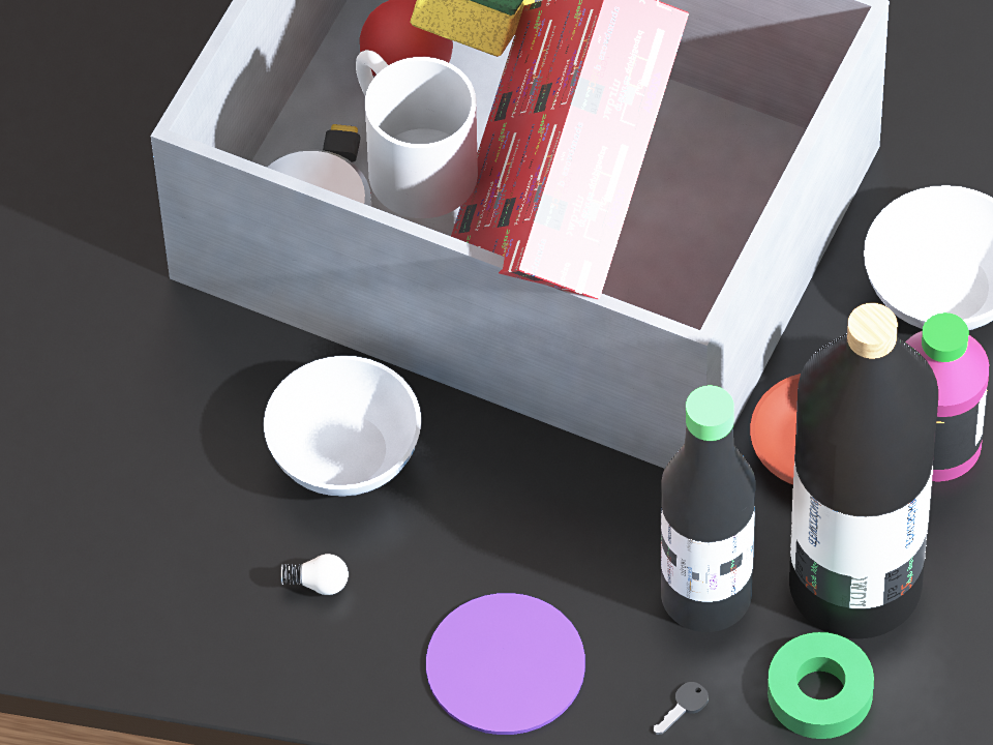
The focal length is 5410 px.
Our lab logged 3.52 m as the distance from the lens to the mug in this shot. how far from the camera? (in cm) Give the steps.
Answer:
Distance ≈ 352.0 cm (given)
Answer: 352.0 cm
